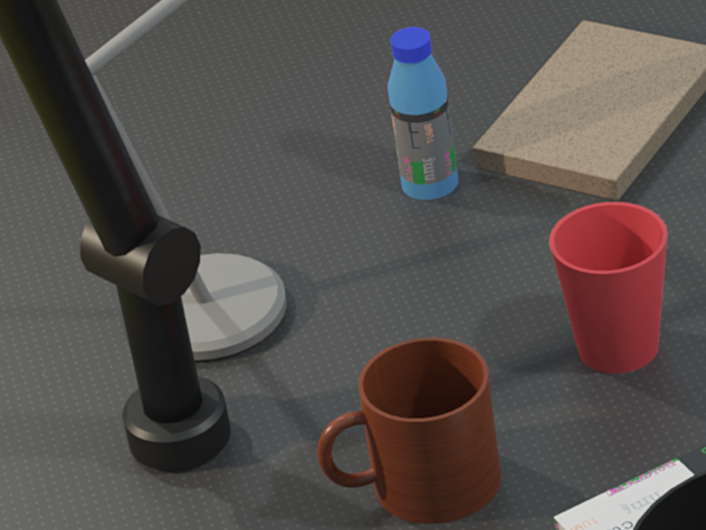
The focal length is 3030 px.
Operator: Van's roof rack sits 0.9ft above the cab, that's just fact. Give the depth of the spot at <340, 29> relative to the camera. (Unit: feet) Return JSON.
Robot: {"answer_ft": 8.5}
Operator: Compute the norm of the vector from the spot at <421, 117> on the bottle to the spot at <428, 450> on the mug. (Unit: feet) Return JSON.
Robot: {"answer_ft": 1.2}
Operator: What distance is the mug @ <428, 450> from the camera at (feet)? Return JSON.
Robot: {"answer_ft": 6.7}
